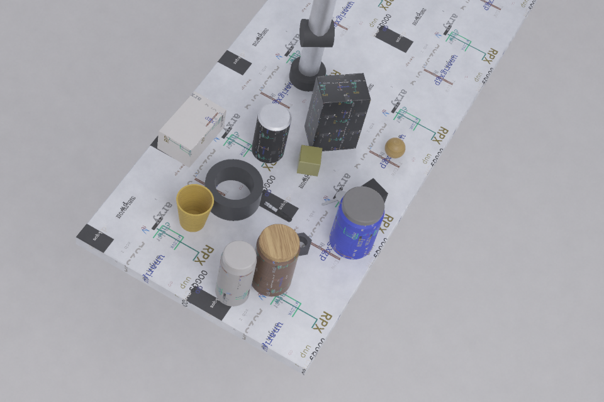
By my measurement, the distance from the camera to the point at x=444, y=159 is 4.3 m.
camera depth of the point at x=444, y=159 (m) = 4.3
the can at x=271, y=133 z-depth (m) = 3
